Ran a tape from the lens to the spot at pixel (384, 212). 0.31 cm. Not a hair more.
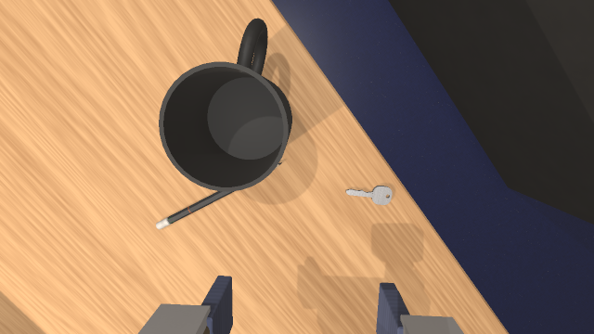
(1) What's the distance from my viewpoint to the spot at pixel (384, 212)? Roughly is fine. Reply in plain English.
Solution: That 0.31 cm doesn't fit this picture. I'd estimate 0.31 m.
